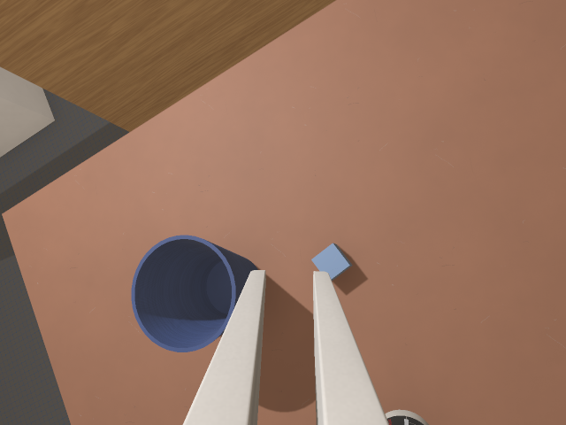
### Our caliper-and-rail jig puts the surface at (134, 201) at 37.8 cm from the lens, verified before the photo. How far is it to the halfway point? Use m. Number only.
0.189

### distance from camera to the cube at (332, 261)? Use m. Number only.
0.306

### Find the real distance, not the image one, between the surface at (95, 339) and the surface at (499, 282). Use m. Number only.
0.332

